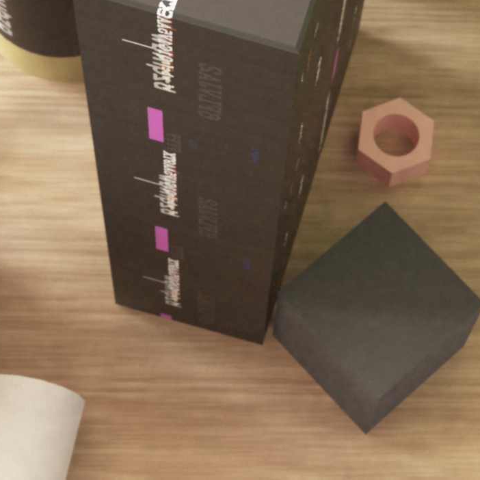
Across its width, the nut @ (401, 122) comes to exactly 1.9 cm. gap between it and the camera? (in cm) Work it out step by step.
Real span ≈ 1.9 cm (as stated)
Opposite edges: (358, 138), (431, 146)
Apparent span = √((431 − 358)² + (146 − 138)²) = 73 px
Focal length ≈ 1720 px
Distance = focal length × real span / apparent span = 1720 × 1.9 / 73 = 44.8 cm
